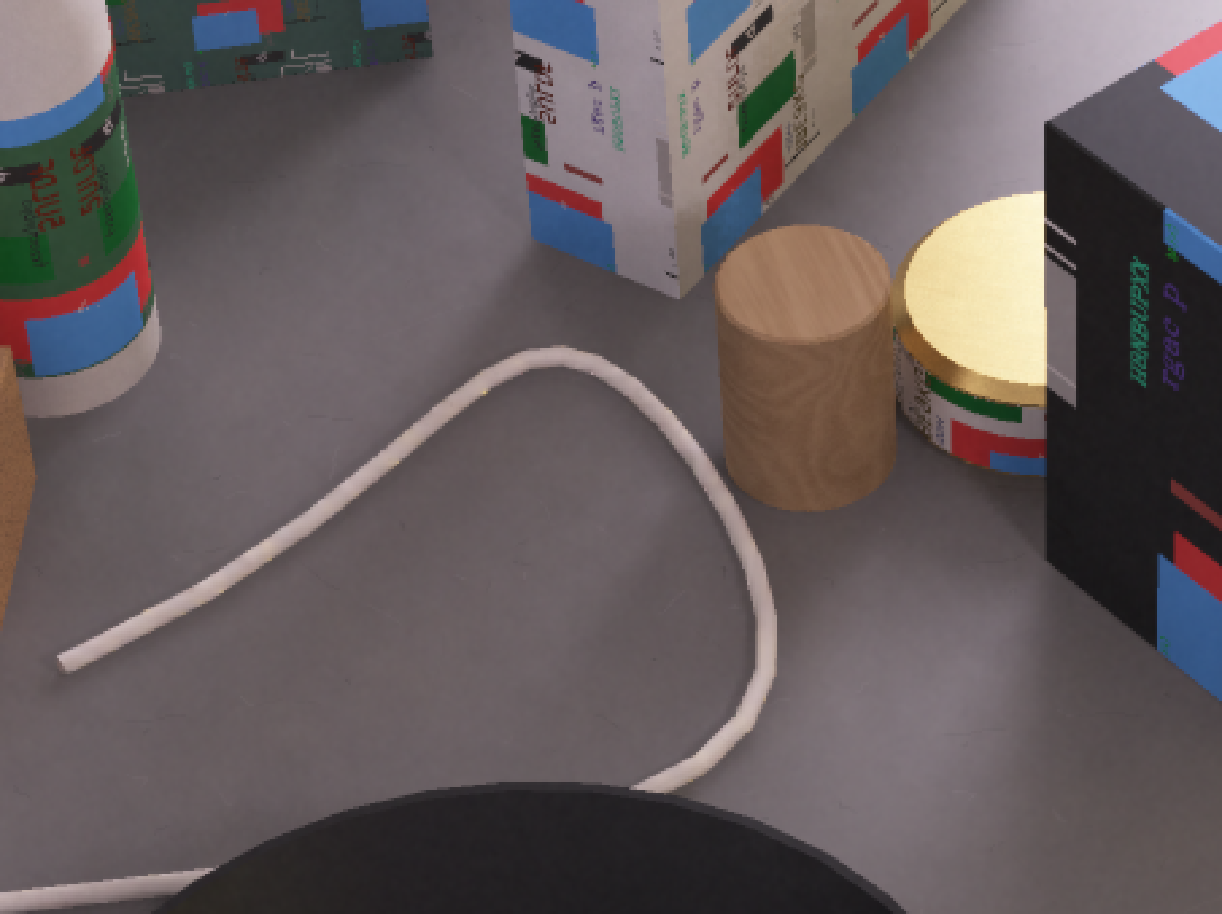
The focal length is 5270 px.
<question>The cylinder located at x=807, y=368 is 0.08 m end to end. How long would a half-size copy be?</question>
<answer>That comes to 0.04 m.</answer>
